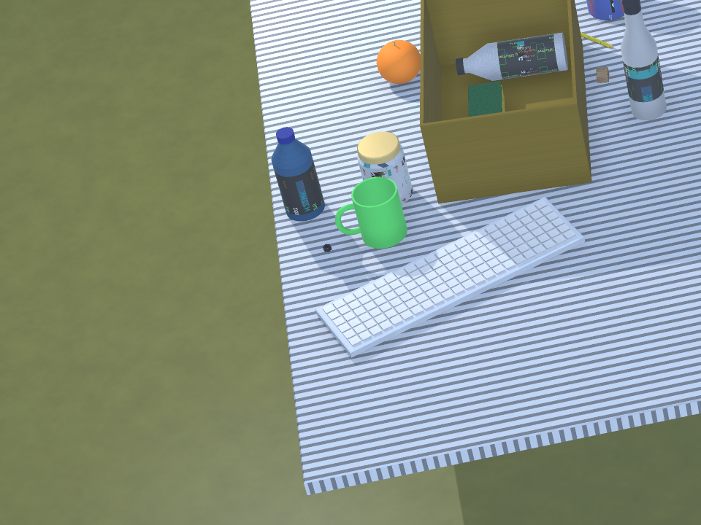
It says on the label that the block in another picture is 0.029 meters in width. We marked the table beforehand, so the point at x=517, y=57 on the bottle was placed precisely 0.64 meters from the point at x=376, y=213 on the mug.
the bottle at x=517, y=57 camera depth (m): 6.87
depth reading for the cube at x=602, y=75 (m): 6.84
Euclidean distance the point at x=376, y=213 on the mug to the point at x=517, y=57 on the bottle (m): 0.64
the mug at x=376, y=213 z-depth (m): 6.49
